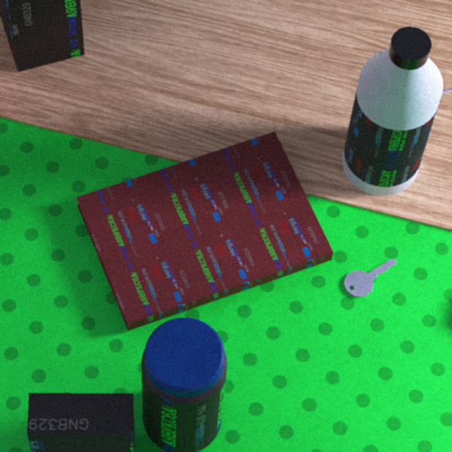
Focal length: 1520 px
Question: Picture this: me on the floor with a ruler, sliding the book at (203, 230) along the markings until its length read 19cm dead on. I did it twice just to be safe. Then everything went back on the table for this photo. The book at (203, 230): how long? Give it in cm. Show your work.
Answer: True size = 19.0 cm (from the question)
Answer: 19.0 cm
